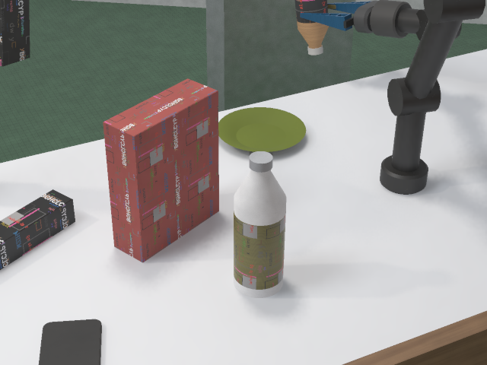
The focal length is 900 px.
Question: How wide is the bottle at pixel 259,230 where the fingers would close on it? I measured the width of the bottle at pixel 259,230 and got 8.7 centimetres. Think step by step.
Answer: True span ≈ 8.7 cm, as given
No estimate is needed, so the answer is 8.7 cm.
